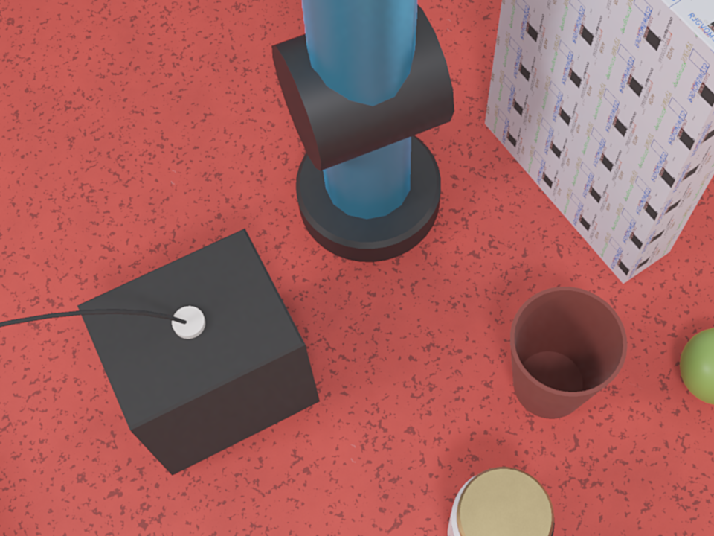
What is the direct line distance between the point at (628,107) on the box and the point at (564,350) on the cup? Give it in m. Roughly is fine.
0.22
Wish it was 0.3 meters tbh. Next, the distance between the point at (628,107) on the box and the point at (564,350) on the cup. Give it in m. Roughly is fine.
0.22
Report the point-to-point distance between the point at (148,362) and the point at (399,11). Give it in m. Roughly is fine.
0.29
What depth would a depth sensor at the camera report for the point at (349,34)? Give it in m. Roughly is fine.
0.61
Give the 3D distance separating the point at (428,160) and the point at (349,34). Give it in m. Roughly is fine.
0.27
